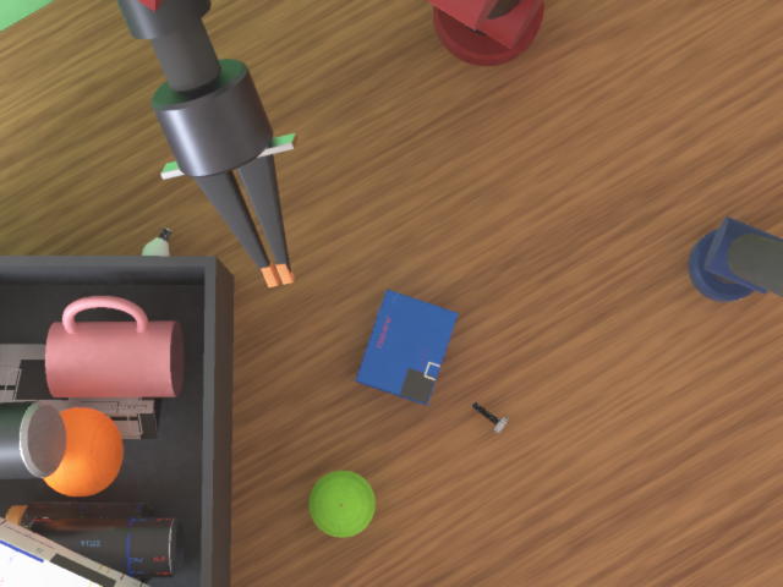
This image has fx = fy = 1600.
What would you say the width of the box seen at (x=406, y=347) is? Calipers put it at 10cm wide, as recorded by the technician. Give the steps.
Physical size = 10.0 cm (from the question)
There's nothing to calculate: the width is 10.0 cm.
